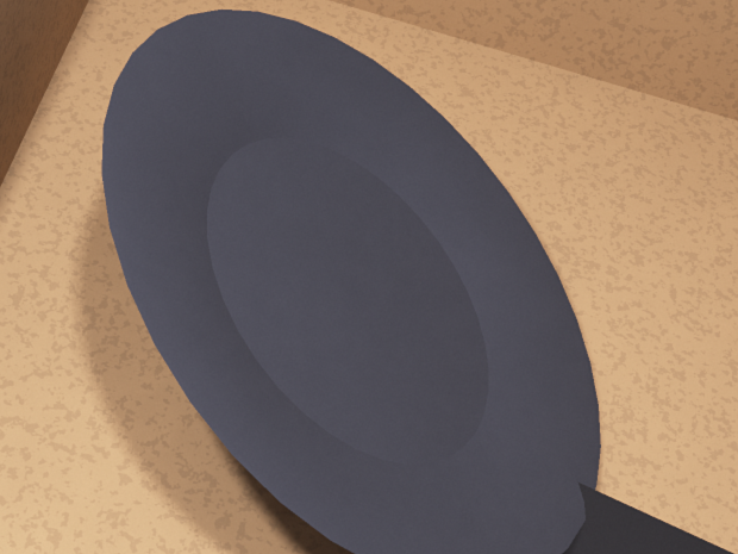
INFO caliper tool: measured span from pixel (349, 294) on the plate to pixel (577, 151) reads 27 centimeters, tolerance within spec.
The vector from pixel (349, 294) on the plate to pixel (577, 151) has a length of 27 centimeters.
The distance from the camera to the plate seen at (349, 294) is 78.5 centimeters.
